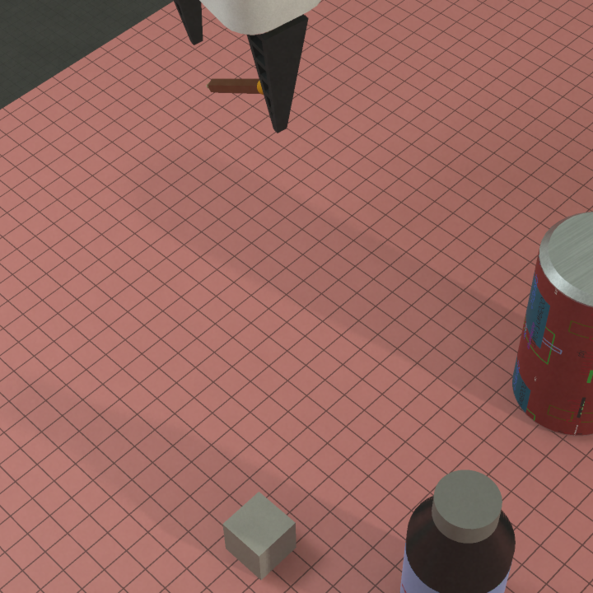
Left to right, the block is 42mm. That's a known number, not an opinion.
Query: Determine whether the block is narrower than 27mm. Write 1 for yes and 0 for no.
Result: 0
